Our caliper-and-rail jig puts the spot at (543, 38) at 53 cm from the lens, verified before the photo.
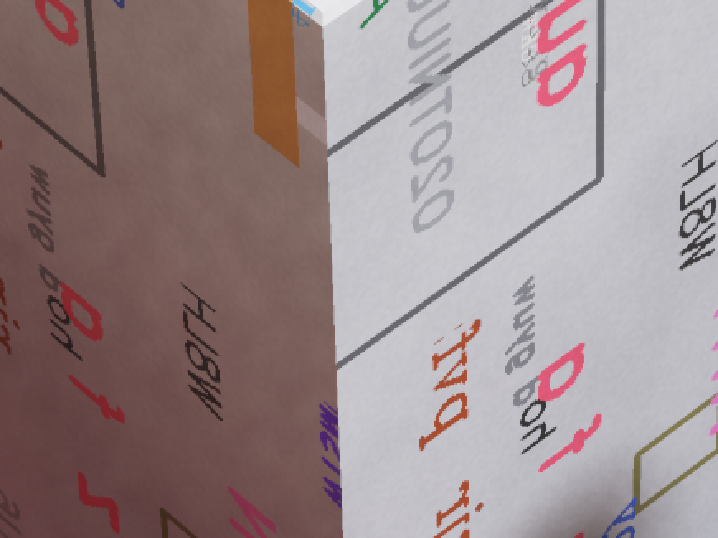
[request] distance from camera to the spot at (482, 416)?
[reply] ~56 cm
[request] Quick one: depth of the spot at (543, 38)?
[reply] 53 cm
